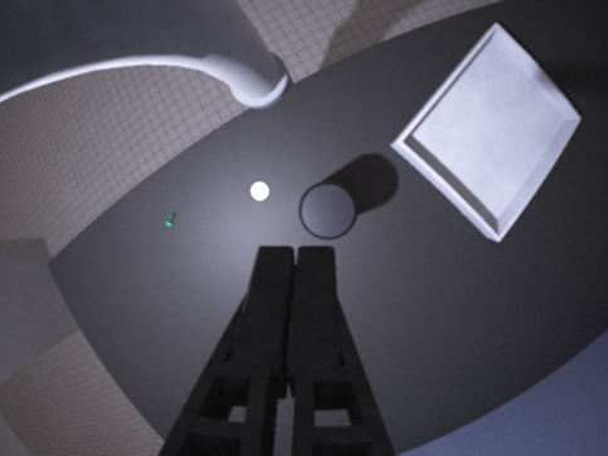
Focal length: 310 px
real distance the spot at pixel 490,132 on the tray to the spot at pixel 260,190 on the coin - 37.5 centimetres.
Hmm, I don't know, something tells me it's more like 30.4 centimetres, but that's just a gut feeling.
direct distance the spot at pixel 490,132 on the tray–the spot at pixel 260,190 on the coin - 37.5 centimetres.
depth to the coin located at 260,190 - 46.5 centimetres.
